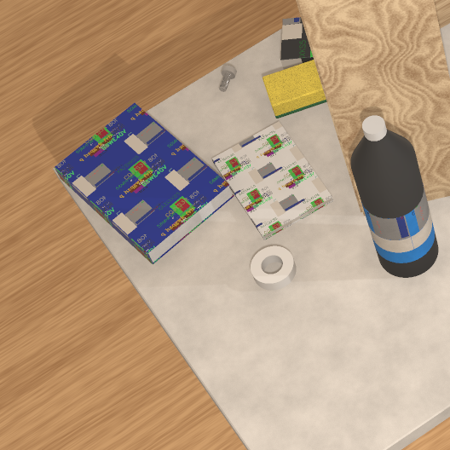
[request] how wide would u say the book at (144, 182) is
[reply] I'd say 17 centimeters.
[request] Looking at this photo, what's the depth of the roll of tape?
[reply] Its depth is about 244 centimeters.
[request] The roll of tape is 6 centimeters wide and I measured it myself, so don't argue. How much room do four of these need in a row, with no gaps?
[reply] It works out to 24 centimeters.
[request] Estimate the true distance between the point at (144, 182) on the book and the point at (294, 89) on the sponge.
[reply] Straight line: 26 centimeters.
